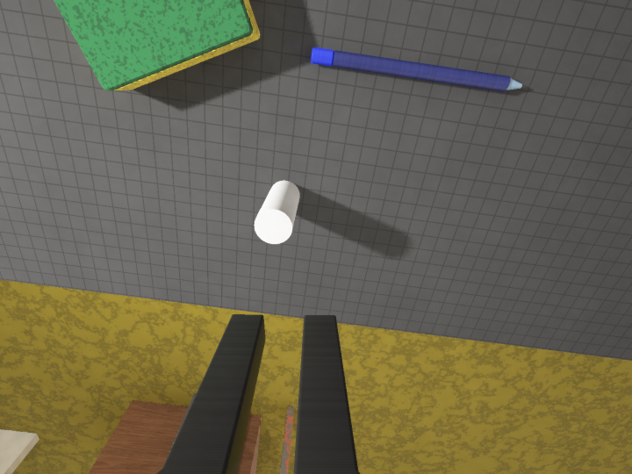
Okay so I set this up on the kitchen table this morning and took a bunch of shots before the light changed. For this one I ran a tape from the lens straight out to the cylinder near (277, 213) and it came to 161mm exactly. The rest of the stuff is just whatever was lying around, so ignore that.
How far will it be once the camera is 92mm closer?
69mm

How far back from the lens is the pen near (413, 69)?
169mm

